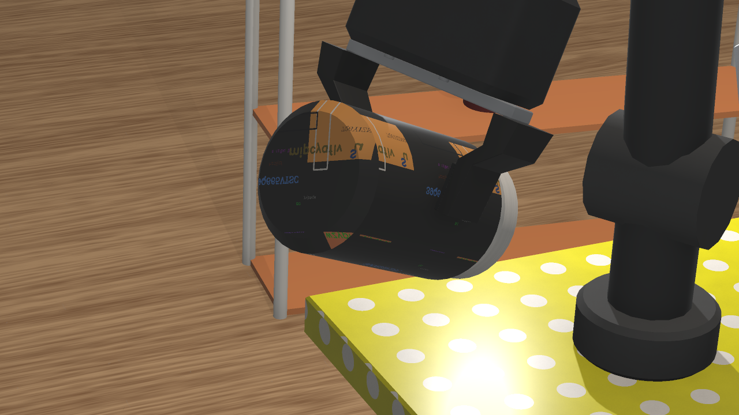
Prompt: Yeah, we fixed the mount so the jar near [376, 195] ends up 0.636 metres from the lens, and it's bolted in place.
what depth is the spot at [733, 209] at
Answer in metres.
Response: 0.928 metres.

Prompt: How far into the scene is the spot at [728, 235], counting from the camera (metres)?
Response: The camera is 1.087 metres from the spot at [728, 235].

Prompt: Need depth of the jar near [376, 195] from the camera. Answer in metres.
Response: The stated value is 0.636 metres.

